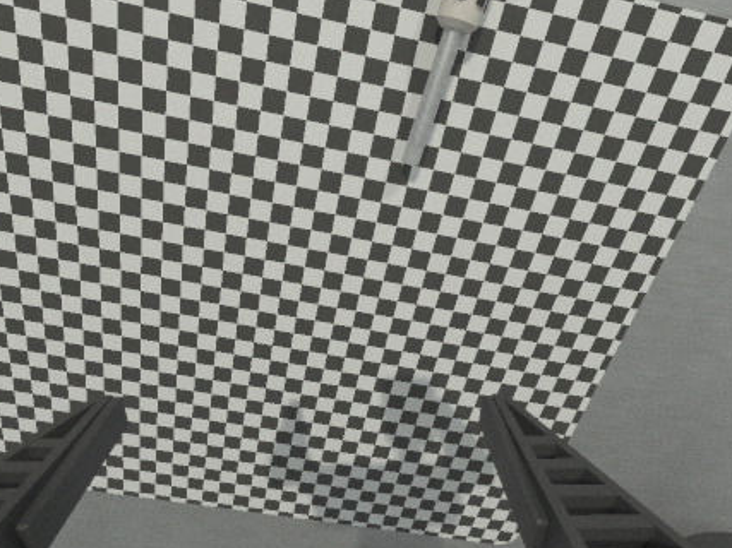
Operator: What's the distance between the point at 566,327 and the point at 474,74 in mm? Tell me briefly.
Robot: About 157 mm.
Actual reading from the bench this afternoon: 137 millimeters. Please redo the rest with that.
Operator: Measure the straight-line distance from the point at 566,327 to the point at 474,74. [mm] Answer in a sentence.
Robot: It comes to 137 mm.
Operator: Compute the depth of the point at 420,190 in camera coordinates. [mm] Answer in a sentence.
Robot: The depth is 183 mm.
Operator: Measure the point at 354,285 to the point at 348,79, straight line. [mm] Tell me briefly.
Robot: 95 mm
